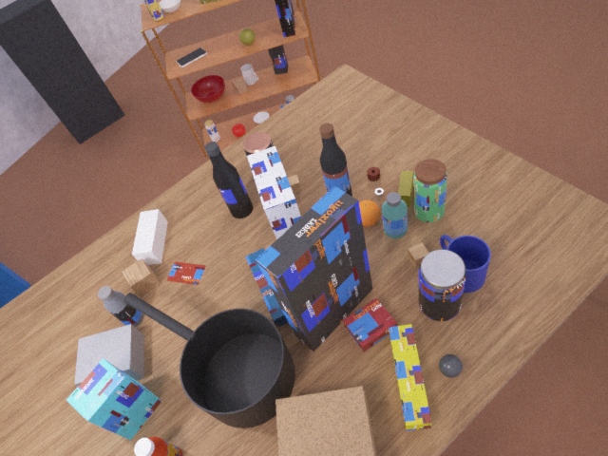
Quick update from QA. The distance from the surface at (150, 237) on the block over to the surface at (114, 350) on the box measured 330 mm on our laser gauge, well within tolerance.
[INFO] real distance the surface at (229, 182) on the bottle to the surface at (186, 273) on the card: 279 mm
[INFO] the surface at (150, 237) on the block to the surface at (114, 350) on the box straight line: 330 mm
